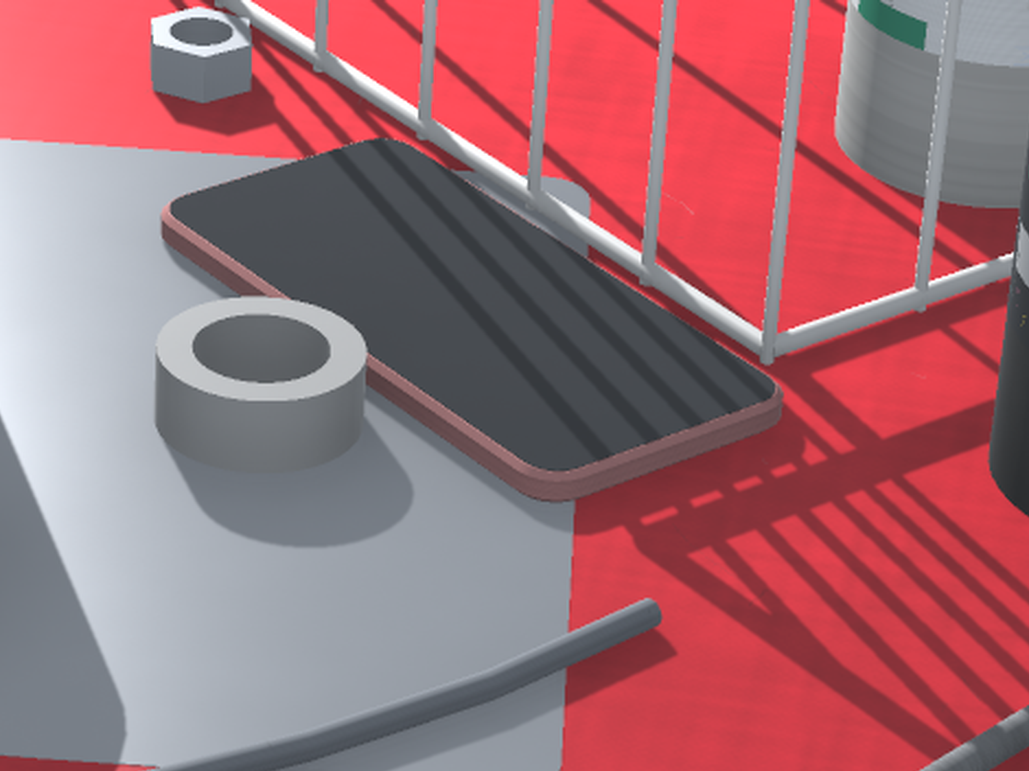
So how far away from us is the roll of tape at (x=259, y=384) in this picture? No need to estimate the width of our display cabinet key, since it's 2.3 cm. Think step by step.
Actual size ≈ 4.7 cm
Opposite edges: (156, 385), (364, 385)
Apparent size = 364 - 156 = 208 px
Focal length ≈ 4960 px
Distance = focal length × actual size / apparent size = 4960 × 4.7 / 208 = 112.1 cm
